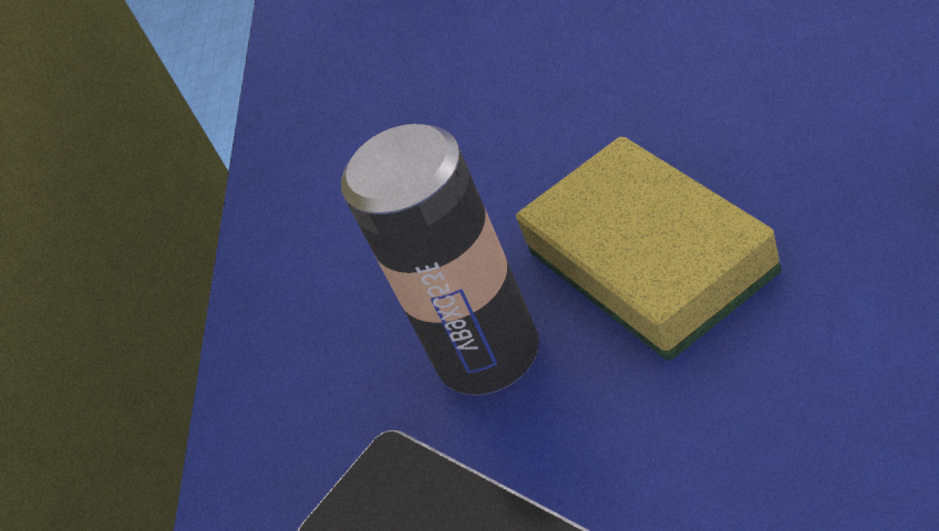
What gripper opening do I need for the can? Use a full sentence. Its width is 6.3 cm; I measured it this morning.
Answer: In reality, the can is 6.3 cm wide.
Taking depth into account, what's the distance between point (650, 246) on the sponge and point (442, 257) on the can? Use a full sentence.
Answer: Point (650, 246) on the sponge and point (442, 257) on the can are 14.2 cm apart.
